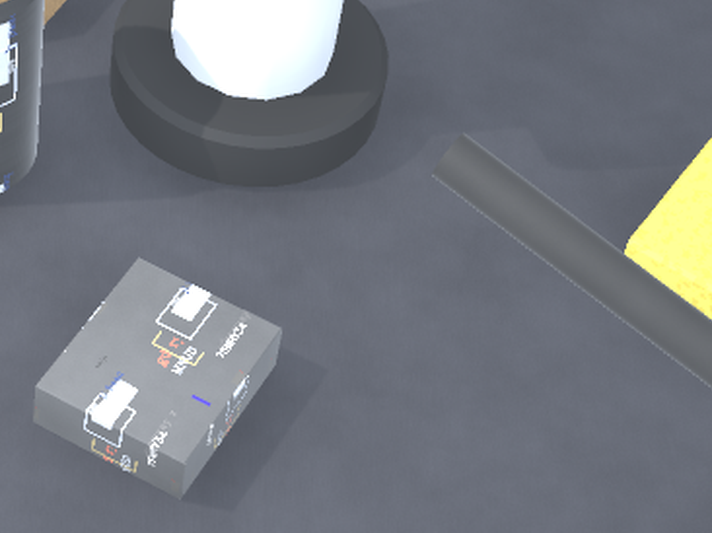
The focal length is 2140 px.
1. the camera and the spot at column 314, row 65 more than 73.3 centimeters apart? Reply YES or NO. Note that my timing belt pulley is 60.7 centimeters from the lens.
YES
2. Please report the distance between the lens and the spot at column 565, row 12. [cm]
113.4 centimeters
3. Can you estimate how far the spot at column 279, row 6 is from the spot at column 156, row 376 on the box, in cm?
18.2 centimeters
